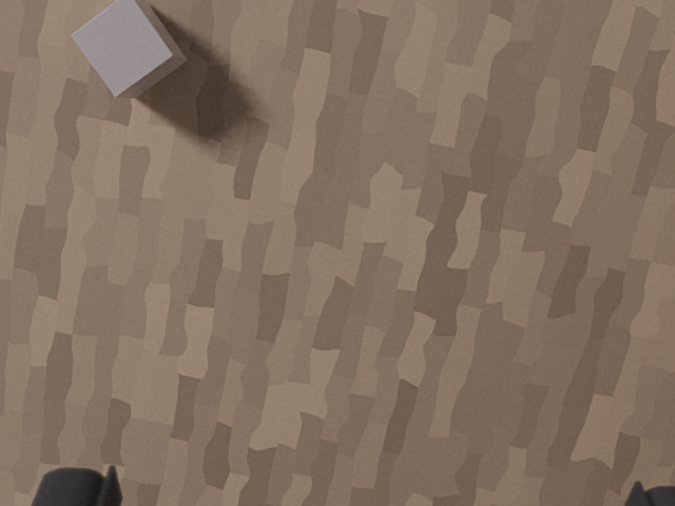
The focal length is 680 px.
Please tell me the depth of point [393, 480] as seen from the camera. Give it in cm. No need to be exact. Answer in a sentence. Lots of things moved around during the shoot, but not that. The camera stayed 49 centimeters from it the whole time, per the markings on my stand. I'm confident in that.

The range from the camera to point [393, 480] is 49 centimeters.

